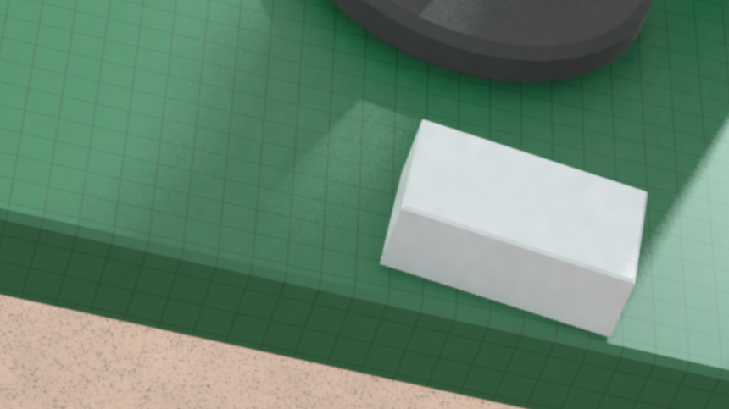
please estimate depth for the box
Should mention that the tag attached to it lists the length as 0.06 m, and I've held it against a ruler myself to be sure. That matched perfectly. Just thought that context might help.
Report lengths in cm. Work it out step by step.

True size ≈ 6.0 cm (your figure)
Endpoints: (398, 190), (636, 267)
Size in pixels = √((636 − 398)² + (267 − 190)²) = 250 px
Focal length ≈ 3230 px
Distance from the camera = focal length × true size / size in pixels = 3230 × 6.0 / 250 = 77.5 cm
